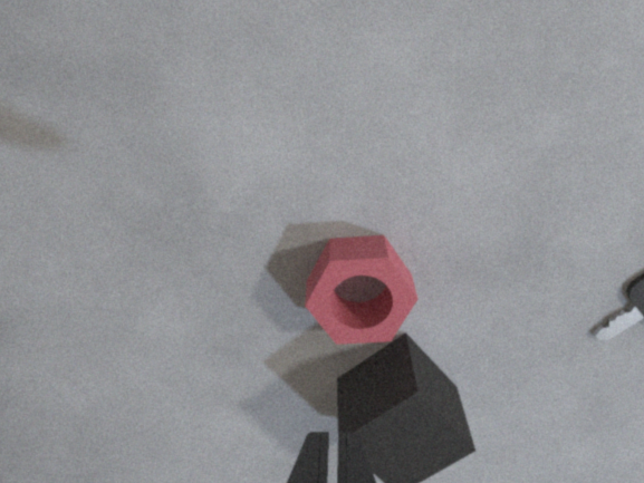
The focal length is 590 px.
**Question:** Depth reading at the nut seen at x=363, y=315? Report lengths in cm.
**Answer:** 24.7

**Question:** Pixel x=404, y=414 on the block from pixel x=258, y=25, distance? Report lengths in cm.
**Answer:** 15.5

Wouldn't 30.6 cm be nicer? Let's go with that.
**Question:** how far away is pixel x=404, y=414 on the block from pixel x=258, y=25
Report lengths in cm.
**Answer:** 15.5

